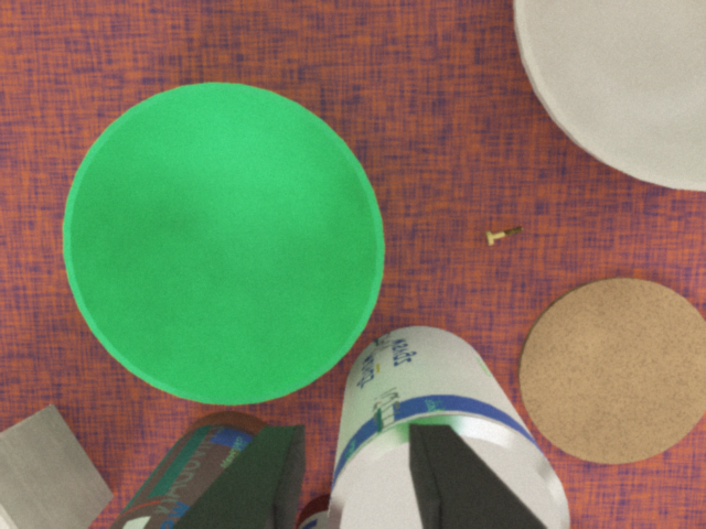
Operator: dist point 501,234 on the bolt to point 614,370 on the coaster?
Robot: approximately 89 millimetres
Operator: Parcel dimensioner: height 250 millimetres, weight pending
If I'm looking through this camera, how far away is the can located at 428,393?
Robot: approximately 170 millimetres
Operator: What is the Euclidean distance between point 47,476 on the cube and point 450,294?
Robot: approximately 211 millimetres
